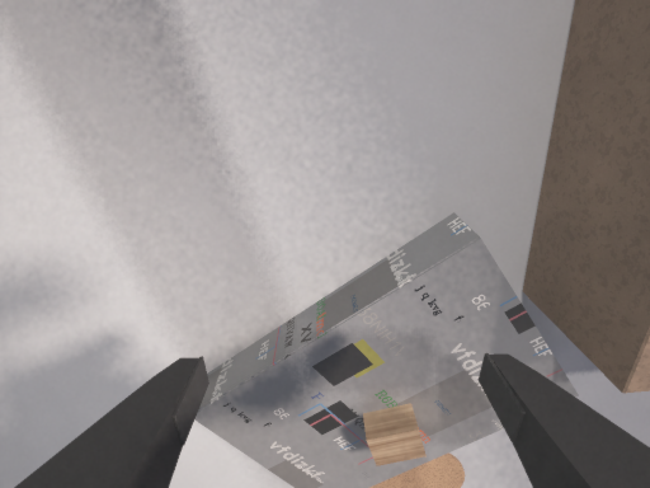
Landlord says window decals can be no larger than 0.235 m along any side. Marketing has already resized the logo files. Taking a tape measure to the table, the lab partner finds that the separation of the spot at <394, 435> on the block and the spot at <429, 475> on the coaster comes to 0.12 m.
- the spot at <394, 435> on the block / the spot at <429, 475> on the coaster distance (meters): 0.12
